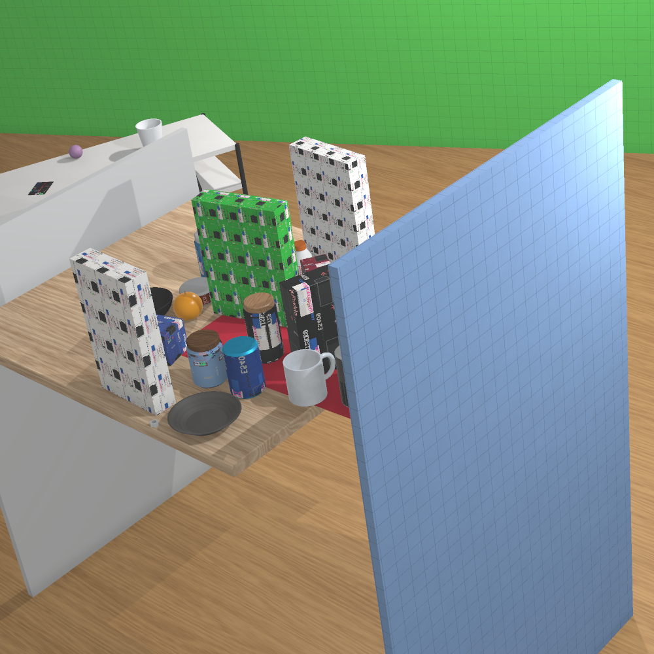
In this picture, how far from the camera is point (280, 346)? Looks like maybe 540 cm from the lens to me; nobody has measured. 293 cm.
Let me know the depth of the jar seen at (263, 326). 288 cm.
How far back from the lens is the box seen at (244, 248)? 299 cm.
